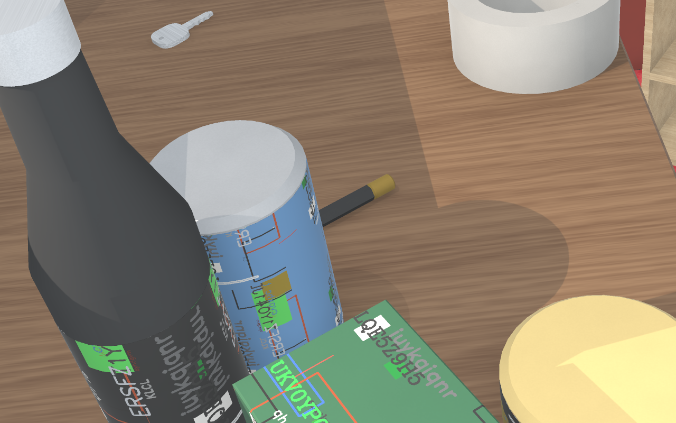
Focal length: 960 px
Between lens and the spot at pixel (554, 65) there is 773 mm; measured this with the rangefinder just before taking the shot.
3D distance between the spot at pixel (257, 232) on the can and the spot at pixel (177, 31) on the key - 490 mm
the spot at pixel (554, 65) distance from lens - 773 mm
